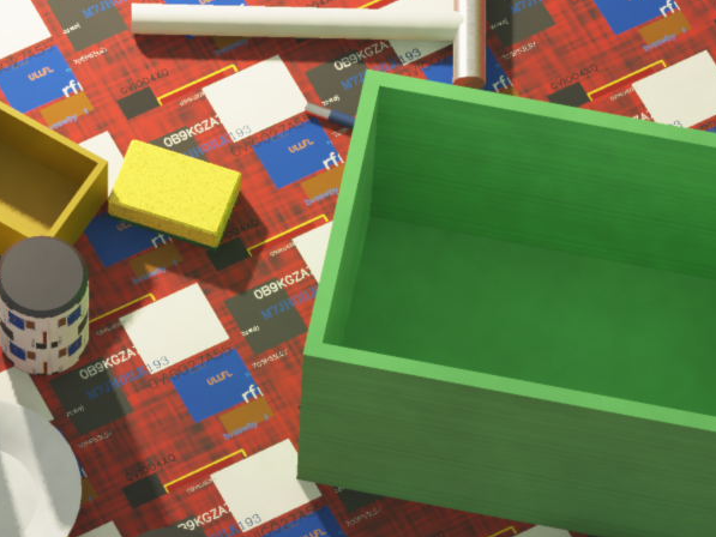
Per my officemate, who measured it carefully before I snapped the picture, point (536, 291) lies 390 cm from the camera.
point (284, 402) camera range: 386 cm.
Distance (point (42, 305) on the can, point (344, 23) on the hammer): 31 cm.
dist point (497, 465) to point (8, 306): 32 cm.
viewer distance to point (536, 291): 390 cm.
